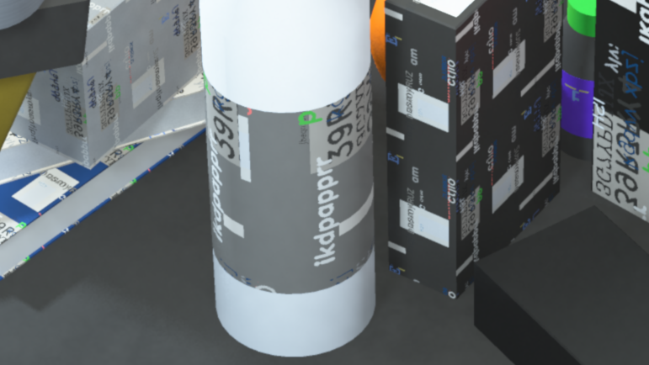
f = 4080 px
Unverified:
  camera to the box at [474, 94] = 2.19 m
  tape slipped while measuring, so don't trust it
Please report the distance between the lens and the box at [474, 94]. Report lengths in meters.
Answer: 1.87
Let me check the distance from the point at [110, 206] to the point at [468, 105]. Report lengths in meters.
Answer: 0.22
